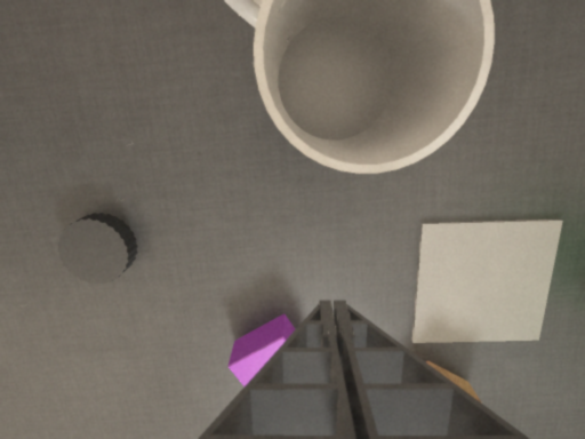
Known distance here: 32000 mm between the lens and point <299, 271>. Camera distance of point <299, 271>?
32000 mm can't be right. It looks like about 260 mm.
